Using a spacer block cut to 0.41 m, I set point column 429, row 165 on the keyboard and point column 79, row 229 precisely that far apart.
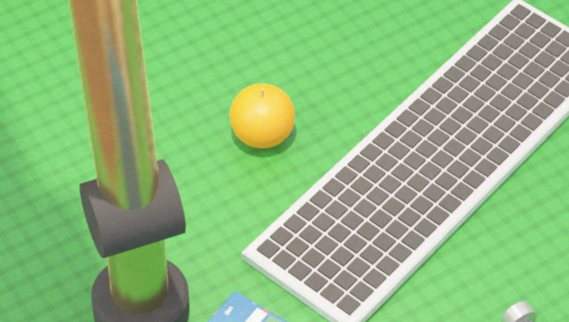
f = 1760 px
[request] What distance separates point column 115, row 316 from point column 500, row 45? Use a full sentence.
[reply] In the real scene, point column 115, row 316 and point column 500, row 45 are separated by 0.61 m, point to point.
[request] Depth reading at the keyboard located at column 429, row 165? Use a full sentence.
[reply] The range from the camera to the keyboard located at column 429, row 165 is 2.05 m.
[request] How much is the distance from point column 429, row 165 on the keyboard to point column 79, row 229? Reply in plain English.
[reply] Straight-line distance, point column 429, row 165 on the keyboard to point column 79, row 229: 0.41 m.
